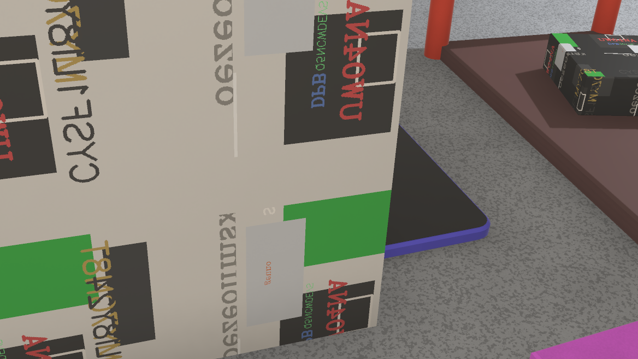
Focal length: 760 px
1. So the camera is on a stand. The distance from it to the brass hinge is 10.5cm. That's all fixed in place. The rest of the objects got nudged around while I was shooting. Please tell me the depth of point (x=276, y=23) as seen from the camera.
Roughly 25.1cm from the viewpoint.
